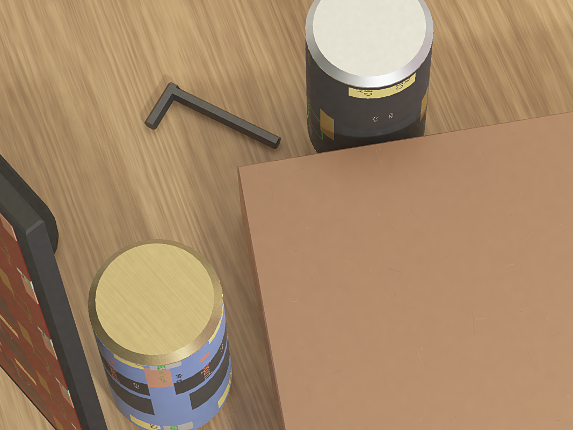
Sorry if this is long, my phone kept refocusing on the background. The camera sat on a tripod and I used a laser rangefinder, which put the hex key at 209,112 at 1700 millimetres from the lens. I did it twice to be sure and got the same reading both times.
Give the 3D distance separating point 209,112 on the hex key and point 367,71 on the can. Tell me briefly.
199 millimetres
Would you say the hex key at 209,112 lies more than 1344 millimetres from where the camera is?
yes
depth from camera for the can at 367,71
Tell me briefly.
The depth is 1538 millimetres.
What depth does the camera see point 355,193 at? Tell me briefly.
Depth: 1589 millimetres.
